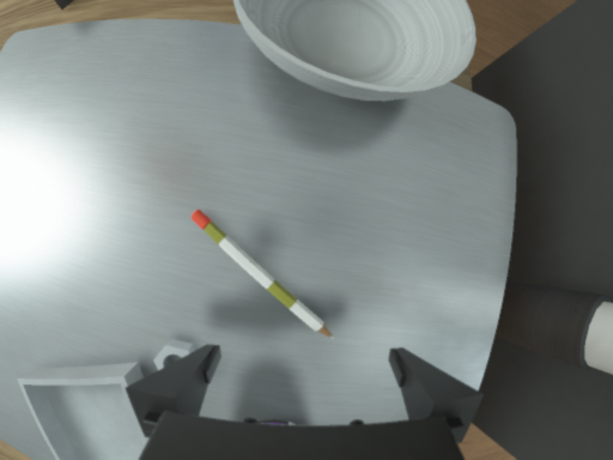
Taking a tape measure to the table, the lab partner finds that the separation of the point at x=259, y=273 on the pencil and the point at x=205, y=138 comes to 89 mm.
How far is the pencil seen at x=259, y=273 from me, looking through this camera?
about 169 mm
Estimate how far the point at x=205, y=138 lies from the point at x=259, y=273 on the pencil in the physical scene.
89 mm
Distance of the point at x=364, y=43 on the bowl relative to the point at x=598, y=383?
about 537 mm
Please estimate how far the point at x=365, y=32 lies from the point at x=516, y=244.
about 525 mm
